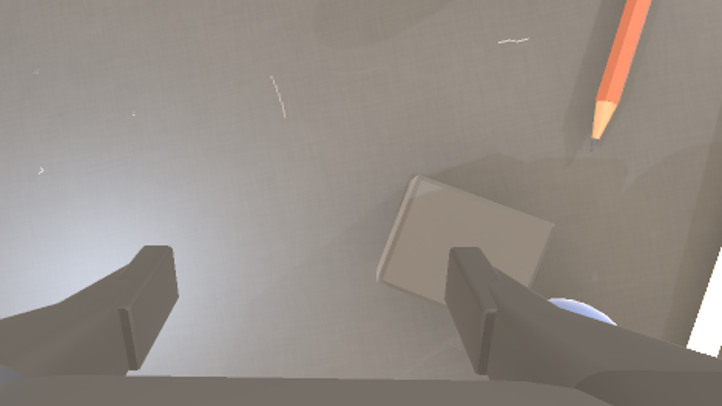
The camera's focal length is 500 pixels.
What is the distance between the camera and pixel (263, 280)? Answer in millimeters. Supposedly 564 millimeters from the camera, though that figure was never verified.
201 millimeters

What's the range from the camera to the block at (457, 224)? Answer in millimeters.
161 millimeters

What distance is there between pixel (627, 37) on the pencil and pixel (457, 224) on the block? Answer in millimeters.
96 millimeters

